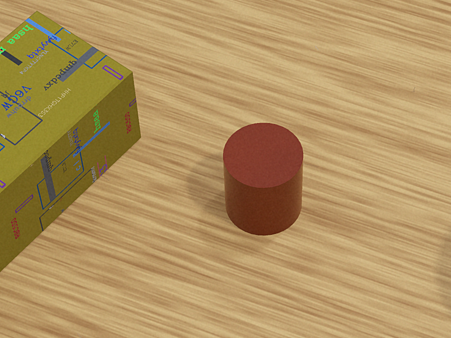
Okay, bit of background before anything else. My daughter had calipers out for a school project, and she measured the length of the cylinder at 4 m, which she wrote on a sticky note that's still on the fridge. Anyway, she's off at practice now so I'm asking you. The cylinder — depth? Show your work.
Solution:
4 m can't be right, so I'll go by the picture.
Physical span ≈ 3.8 cm
Endpoints: (263, 122), (263, 235)
Apparent span = 235 - 122 = 113 px
Focal length ≈ 1370 px
Distance from the camera = focal length · physical span / apparent span = 1370 · 3.8 / 113 = 46.1 cm
